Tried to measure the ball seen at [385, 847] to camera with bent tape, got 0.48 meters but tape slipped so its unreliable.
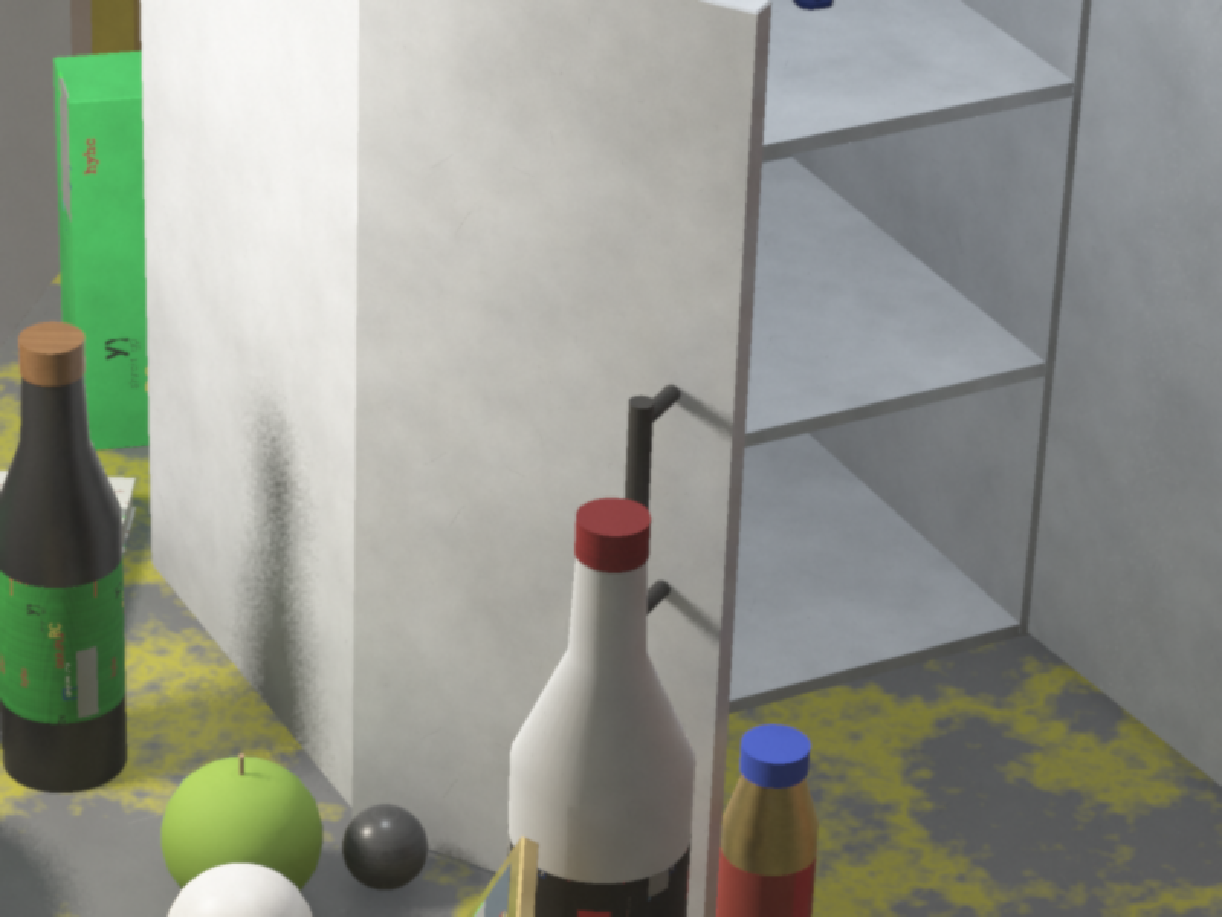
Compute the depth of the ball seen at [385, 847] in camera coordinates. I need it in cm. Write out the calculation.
Real span ~ 3.9 cm
Opposite edges: (342, 847), (426, 847)
Span in pixels = 426 - 342 = 84 px
Focal length ~ 4300 px
Depth = focal length * real span / span in pixels = 4300 * 3.9 / 84 = 199.6 cm
